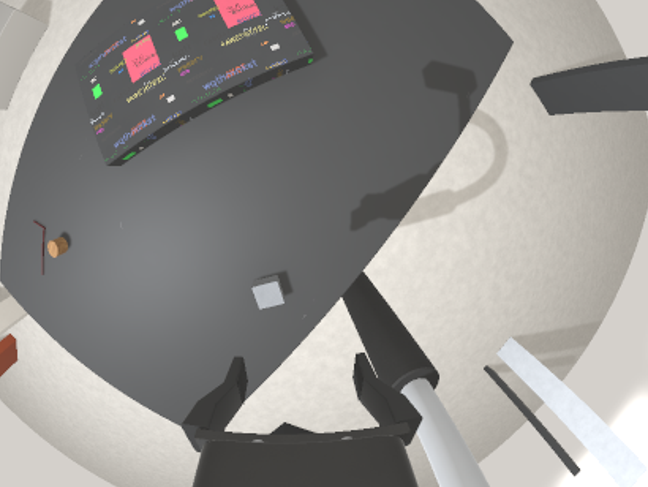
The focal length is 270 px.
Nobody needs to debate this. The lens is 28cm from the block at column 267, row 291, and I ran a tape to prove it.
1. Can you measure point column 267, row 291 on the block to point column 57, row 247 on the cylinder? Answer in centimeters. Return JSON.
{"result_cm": 28.6}
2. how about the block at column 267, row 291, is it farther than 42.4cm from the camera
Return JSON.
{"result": false}
